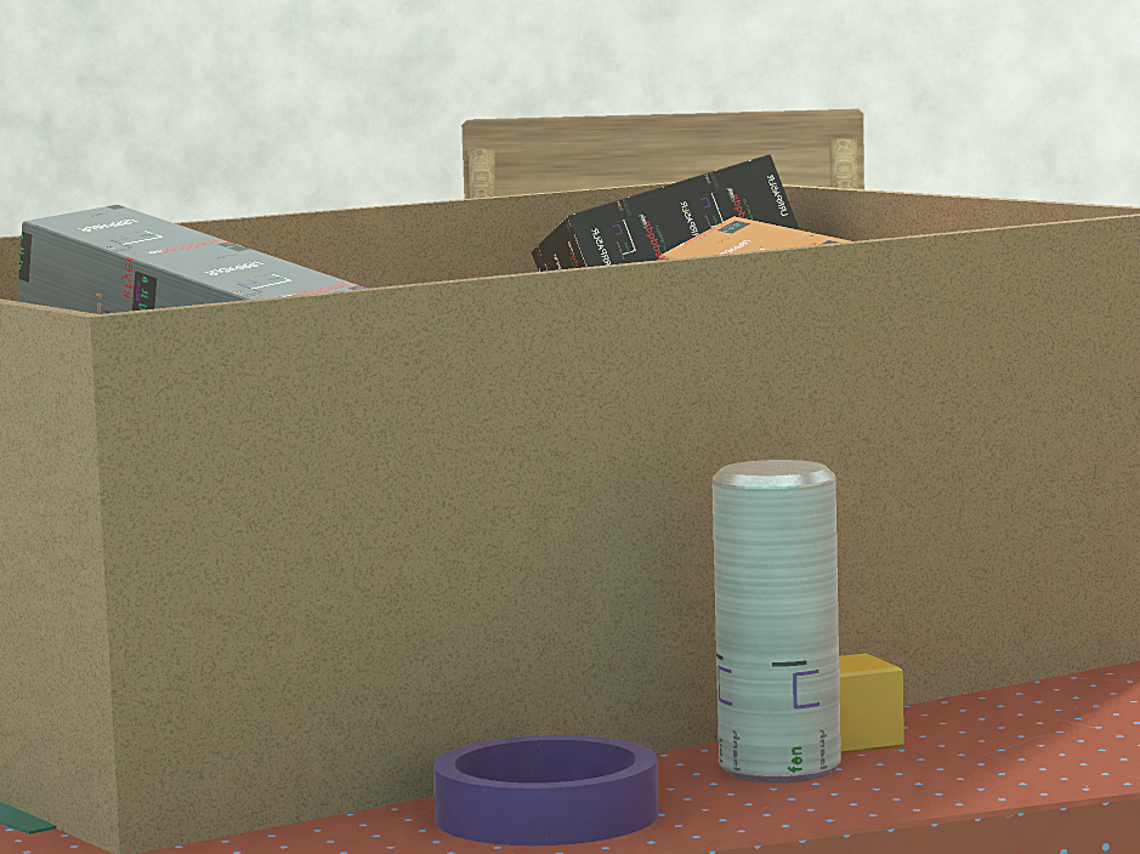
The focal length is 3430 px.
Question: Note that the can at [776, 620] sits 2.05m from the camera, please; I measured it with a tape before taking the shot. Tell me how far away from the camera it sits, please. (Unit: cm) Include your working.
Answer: Distance = 205.0 cm, as given
Answer: 205.0 cm
